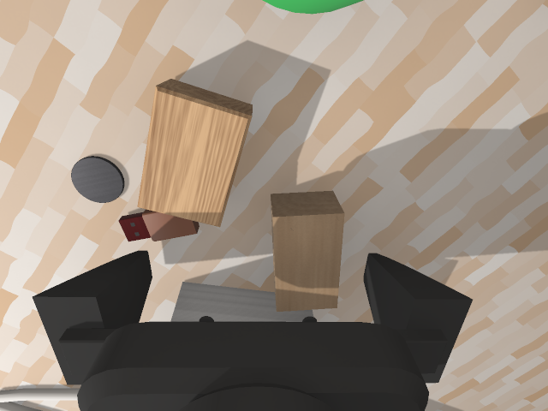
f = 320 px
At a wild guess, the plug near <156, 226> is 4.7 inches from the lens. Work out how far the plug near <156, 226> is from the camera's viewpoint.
It's roughly 5.8 inches from the lens.

